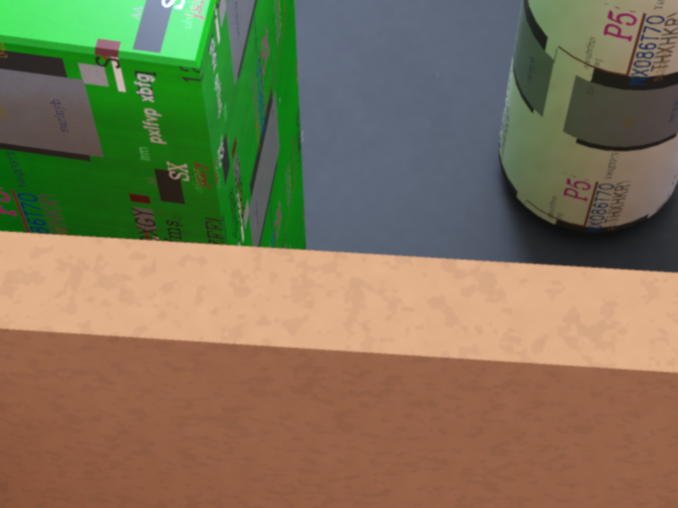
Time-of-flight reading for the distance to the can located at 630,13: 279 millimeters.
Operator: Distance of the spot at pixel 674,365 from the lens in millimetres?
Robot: 151 millimeters
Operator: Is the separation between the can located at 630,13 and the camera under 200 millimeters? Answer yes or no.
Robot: no
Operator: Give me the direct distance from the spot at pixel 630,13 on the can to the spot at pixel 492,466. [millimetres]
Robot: 127 millimeters
